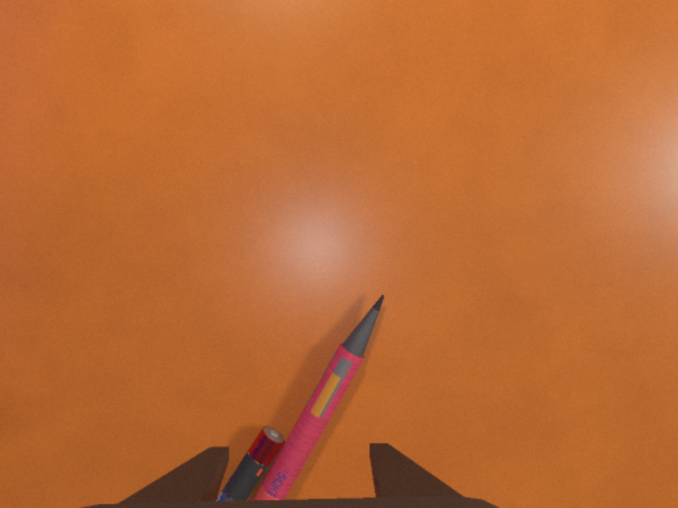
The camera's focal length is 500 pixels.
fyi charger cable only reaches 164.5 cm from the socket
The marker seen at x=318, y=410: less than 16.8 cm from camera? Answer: nope
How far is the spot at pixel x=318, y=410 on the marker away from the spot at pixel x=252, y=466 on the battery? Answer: 4.7 cm
